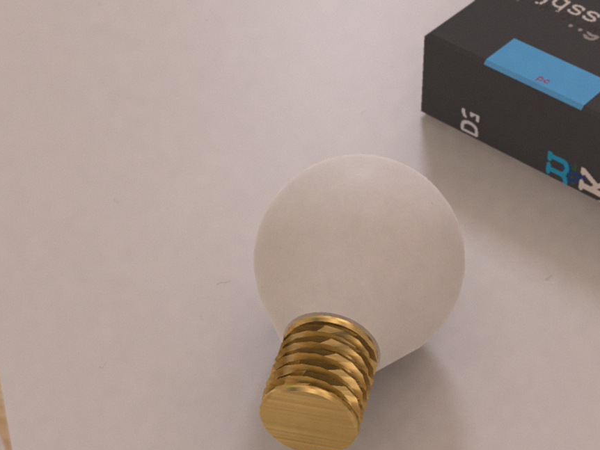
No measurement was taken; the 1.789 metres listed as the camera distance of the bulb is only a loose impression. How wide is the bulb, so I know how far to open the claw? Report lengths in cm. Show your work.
Distance from the camera ≈ 24.7 cm
Endpoints: (265, 307), (457, 299)
Span in the image = √((457 - 265)² + (307 - 299)²) = 192 px
Focal length ≈ 1420 px
Actual span = distance from the camera · span in the image / focal length = 24.7 · 192 / 1420 = 3.3 cm
